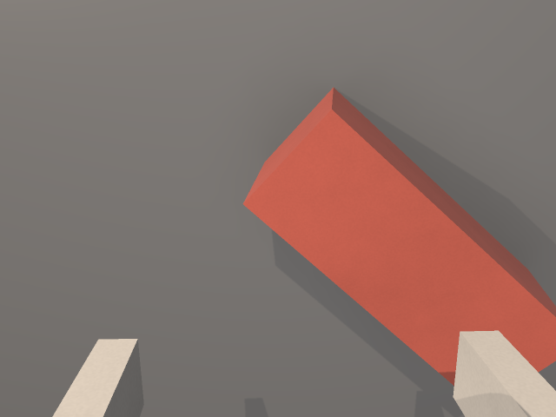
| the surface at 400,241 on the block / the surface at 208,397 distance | 17.8 cm. |
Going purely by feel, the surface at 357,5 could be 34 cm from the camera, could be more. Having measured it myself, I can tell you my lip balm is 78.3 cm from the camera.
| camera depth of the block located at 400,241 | 18.2 cm. |
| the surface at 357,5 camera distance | 20.8 cm. |
